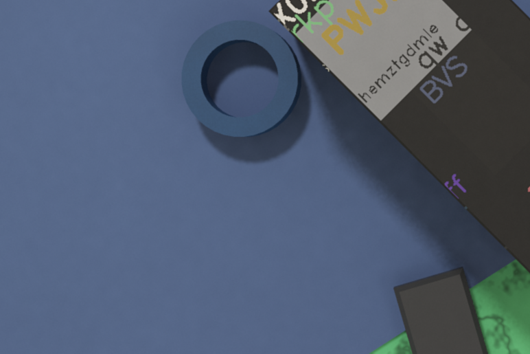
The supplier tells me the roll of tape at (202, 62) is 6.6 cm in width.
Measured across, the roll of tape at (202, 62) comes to 6.6 cm.
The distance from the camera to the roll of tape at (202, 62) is 95.7 cm.
